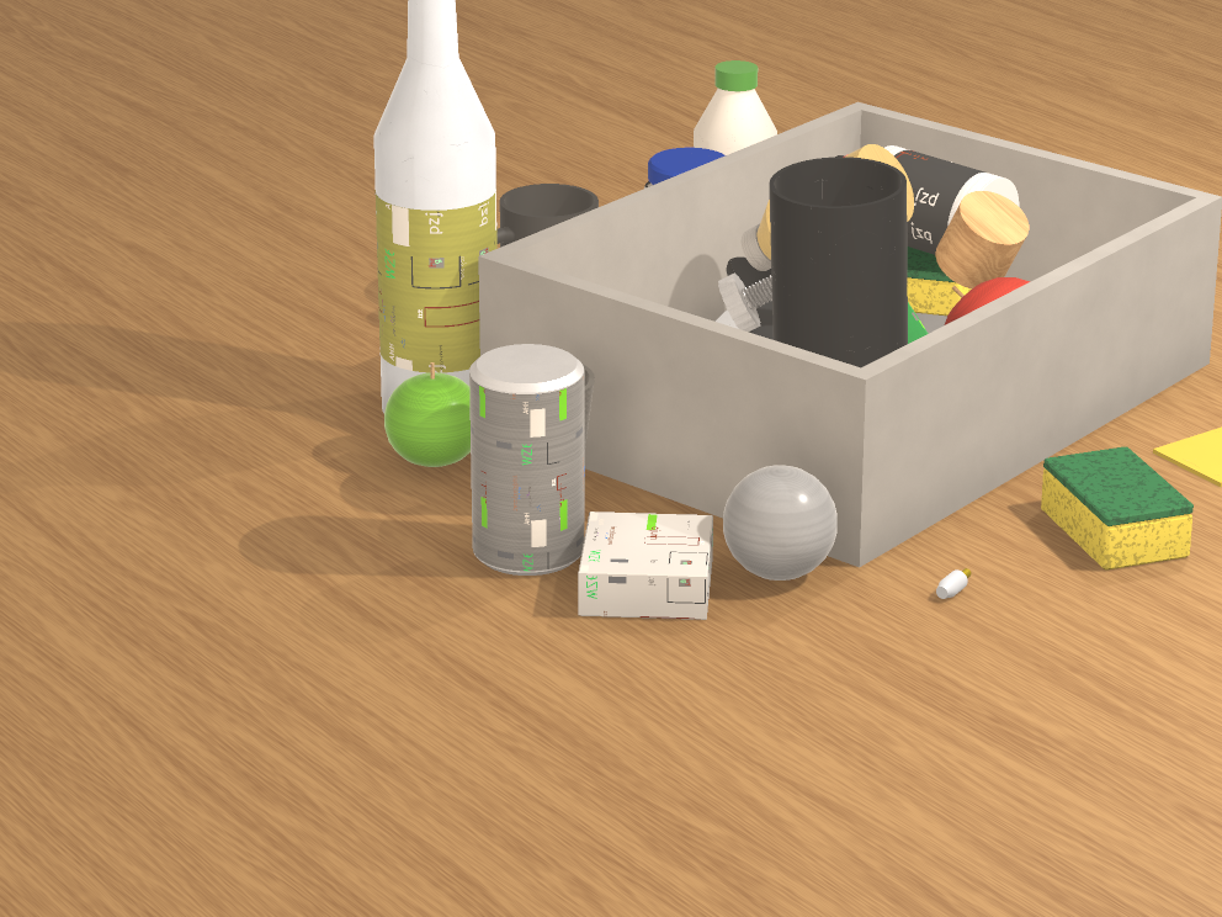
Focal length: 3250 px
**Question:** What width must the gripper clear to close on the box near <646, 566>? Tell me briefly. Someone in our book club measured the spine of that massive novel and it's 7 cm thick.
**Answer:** In reality, the box near <646, 566> is 7 cm wide.

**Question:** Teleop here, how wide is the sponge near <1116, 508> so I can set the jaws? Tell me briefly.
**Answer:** In reality, the sponge near <1116, 508> is 8 cm wide.

